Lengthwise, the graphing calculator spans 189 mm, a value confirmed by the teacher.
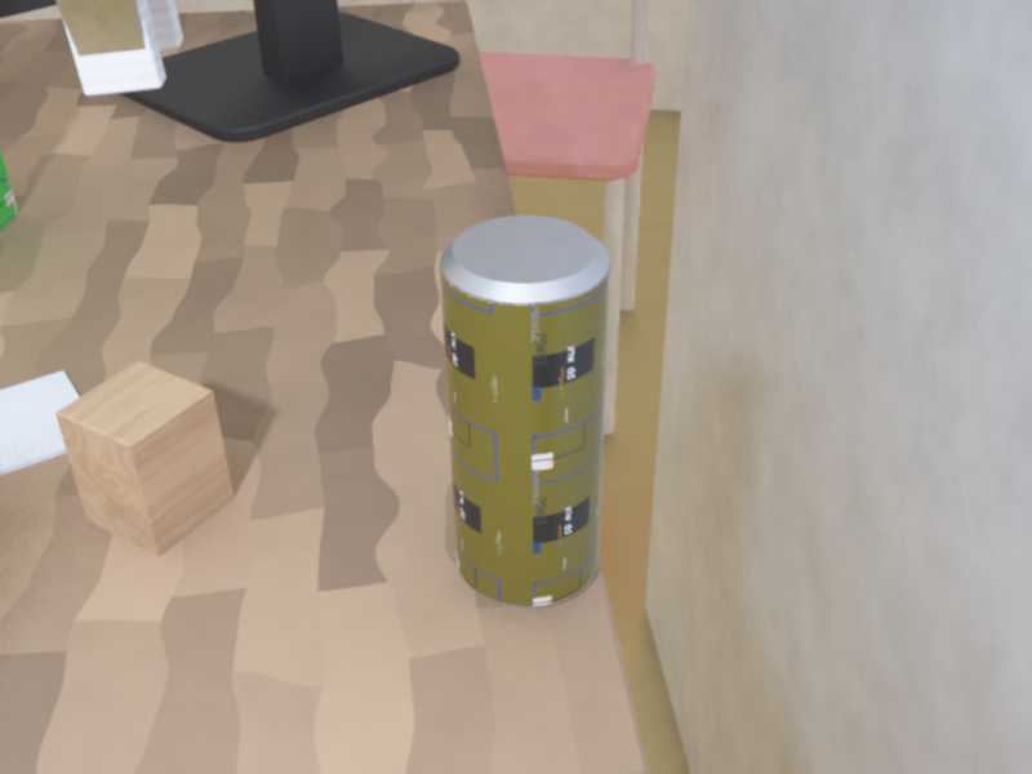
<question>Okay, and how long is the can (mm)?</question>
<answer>138 mm.</answer>
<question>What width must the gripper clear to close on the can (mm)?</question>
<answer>51 mm.</answer>
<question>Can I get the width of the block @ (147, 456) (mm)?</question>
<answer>57 mm.</answer>
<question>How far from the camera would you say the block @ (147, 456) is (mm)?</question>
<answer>418 mm.</answer>
